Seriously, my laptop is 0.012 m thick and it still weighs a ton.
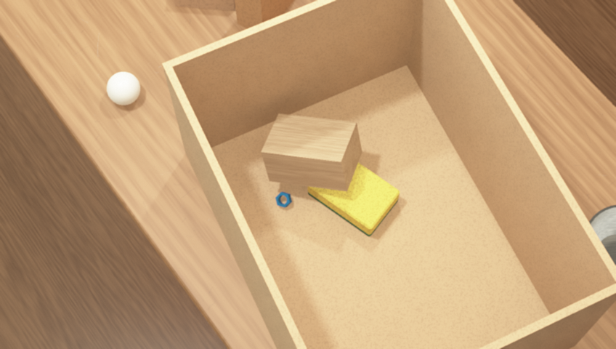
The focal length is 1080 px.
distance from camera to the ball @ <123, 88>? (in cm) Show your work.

True size ≈ 3.8 cm
Endpoints: (112, 76), (135, 100)
Size in the image = sqrt((135 - 112)^2 + (100 - 76)^2) = 33 px
Depth = focal length * true size / size in the image = 1080 * 3.8 / 33 = 124.4 cm
